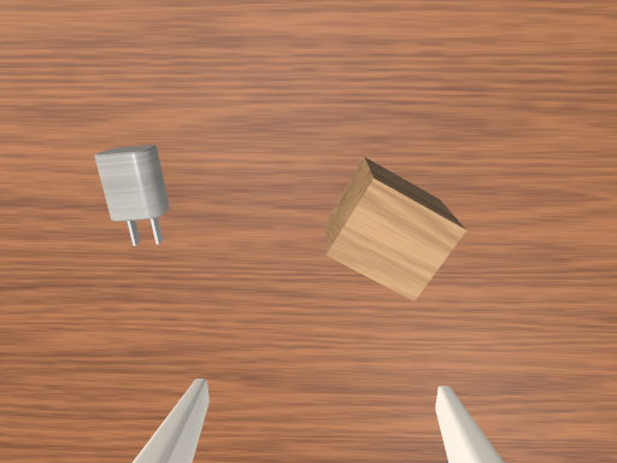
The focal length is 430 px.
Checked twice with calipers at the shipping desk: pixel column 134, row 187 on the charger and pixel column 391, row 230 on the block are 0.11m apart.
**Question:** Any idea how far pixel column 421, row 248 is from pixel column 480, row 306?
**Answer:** 0.077m

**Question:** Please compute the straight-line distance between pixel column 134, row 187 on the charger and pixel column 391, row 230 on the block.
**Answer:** 0.11m

